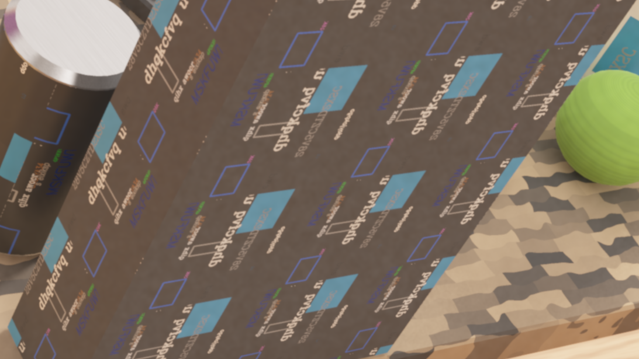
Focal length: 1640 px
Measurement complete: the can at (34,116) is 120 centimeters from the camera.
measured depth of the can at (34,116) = 120 centimeters
